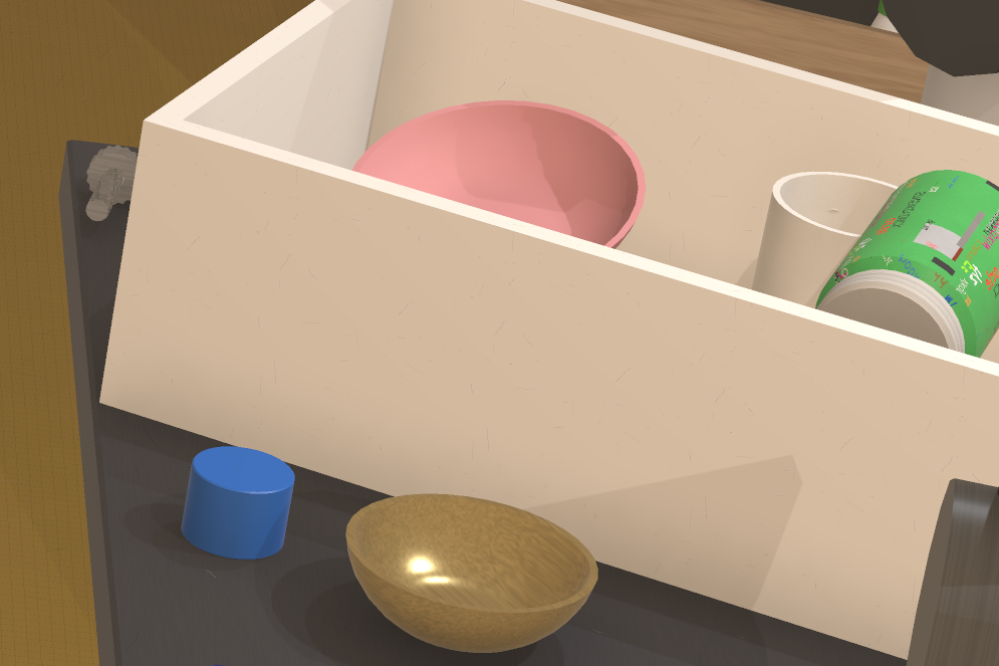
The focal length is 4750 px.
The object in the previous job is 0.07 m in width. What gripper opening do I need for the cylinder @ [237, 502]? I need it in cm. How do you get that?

Distance ≈ 175.6 cm
Edges: (186, 494), (288, 511)
Size in pixels = √((288 - 186)² + (511 - 494)²) = 103 px
True size = distance × size in pixels / focal length = 175.6 × 103 / 4750 = 3.8 cm
